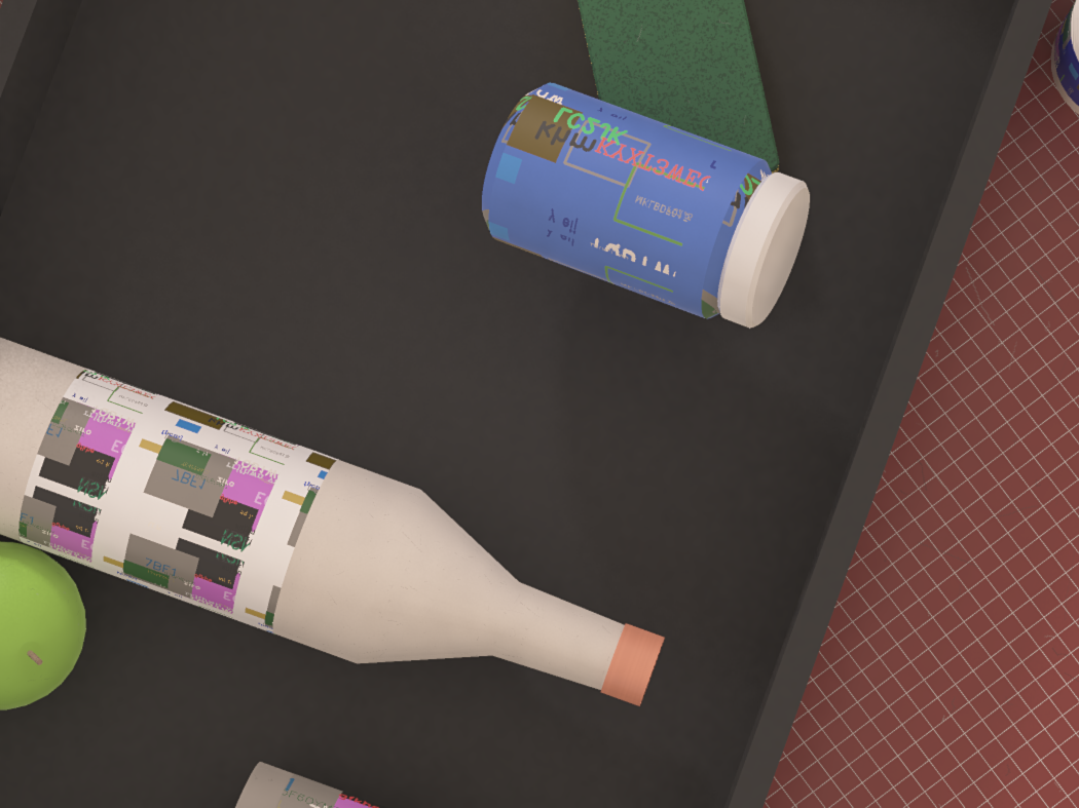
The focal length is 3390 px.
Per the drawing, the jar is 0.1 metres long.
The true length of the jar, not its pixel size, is 0.1 metres.
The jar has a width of 0.05 metres.
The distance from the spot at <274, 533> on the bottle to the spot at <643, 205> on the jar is 0.15 metres.
